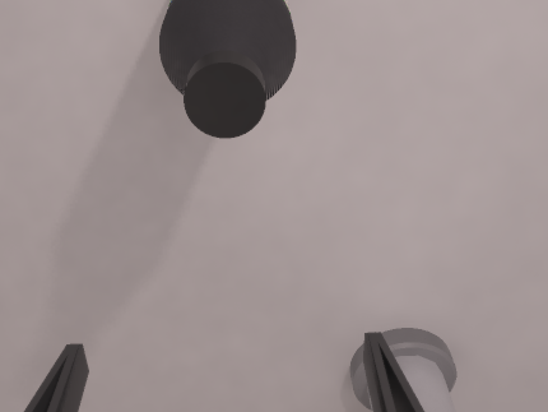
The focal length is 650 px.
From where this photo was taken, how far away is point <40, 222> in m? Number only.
0.487
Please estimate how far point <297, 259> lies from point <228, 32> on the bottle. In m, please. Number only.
0.291
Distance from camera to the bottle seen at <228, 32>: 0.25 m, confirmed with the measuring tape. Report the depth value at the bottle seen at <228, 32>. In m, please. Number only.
0.25
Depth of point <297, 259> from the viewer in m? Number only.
0.517
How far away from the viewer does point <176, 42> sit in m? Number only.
0.264
